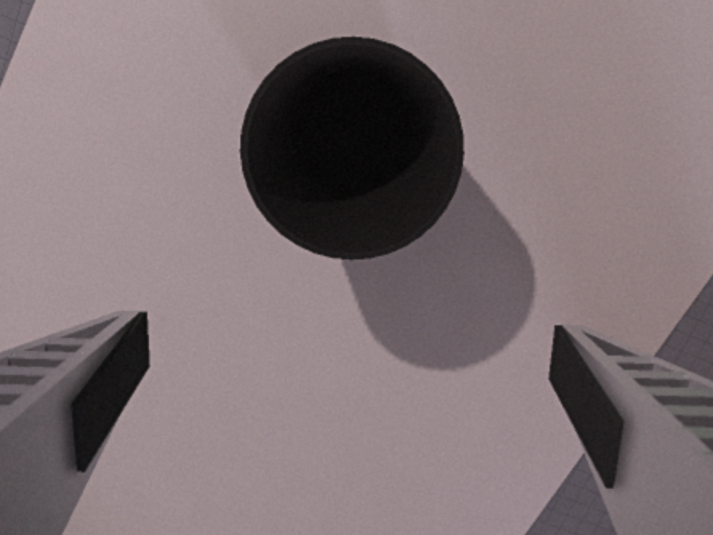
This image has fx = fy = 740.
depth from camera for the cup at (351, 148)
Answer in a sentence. The range from the camera to the cup at (351, 148) is 0.38 m.
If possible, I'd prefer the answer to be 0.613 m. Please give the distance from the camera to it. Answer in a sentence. The camera is separated from the cup at (351, 148) by 0.38 m.
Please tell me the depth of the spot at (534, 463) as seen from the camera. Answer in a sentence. The distance between the lens and the spot at (534, 463) is 0.443 m.
